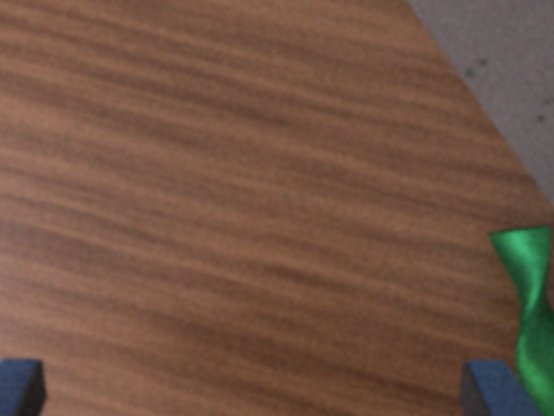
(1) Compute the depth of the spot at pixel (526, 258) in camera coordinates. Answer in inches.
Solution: Approx. 5.8 inches.
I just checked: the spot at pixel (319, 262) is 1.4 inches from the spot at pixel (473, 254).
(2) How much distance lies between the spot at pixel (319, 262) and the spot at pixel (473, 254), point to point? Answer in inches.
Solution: 1.4 inches.
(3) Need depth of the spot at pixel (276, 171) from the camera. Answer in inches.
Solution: Approx. 6.3 inches.
